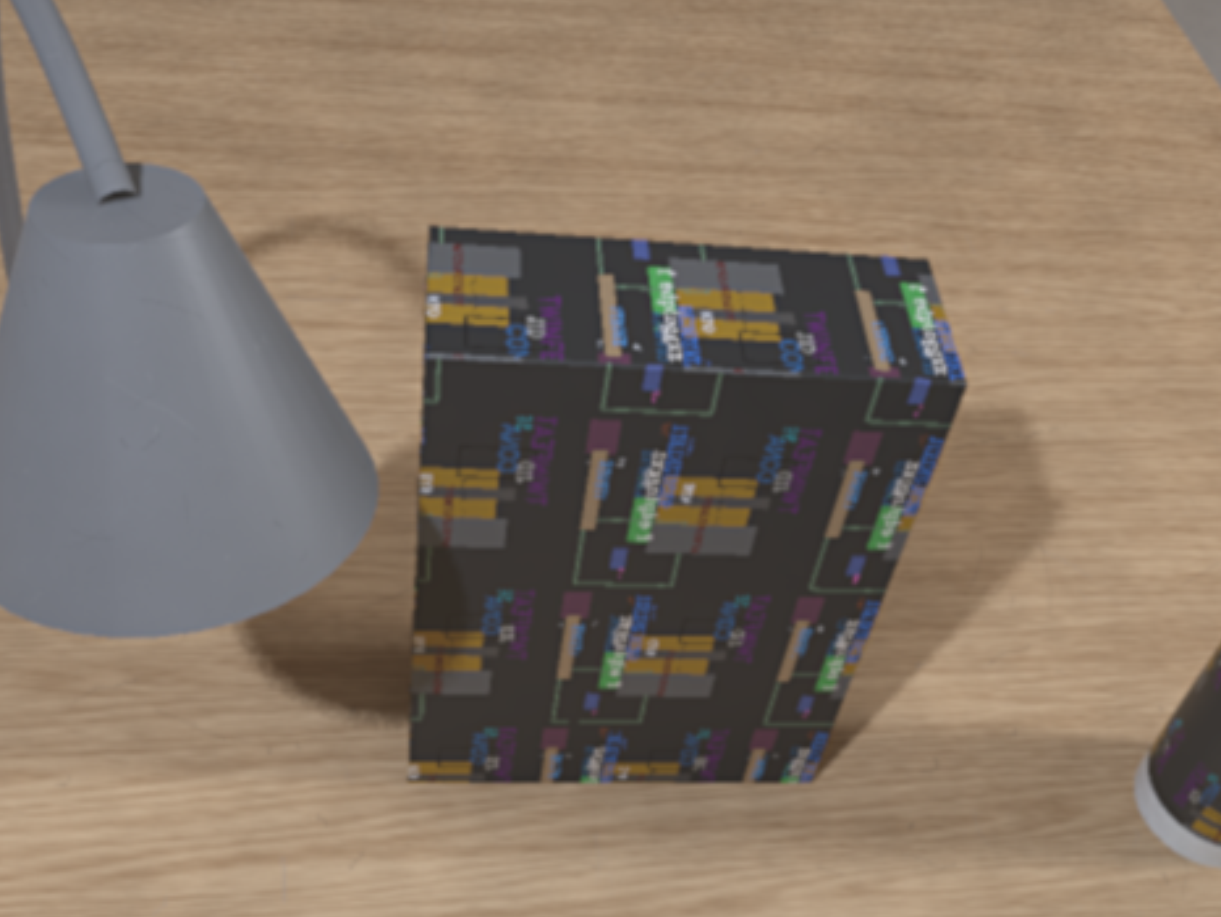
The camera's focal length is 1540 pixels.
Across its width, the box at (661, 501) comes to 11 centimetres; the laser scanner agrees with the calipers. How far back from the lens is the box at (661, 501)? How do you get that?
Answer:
Actual span = 11.0 cm (from the question)
Edges: (417, 503), (912, 523)
Span in pixels = √((912 - 417)² + (523 - 503)²) = 495 px
Distance = focal length × actual span / span in pixels = 1540 × 11.0 / 495 = 34.2 cm
